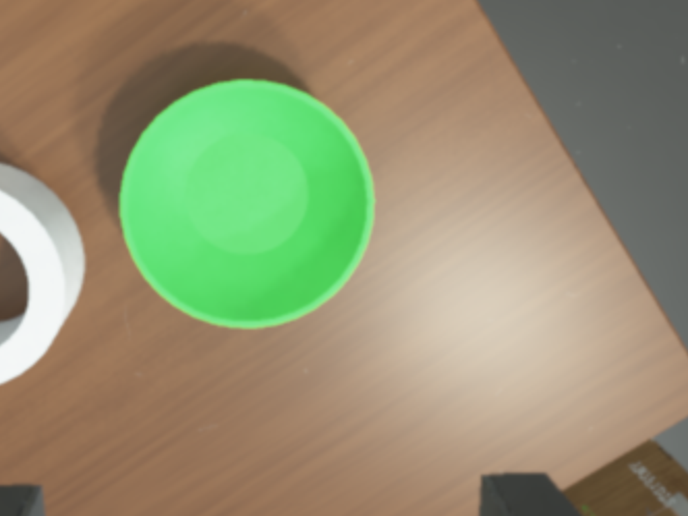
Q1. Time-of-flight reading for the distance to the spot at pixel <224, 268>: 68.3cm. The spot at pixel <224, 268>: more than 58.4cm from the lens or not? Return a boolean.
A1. True

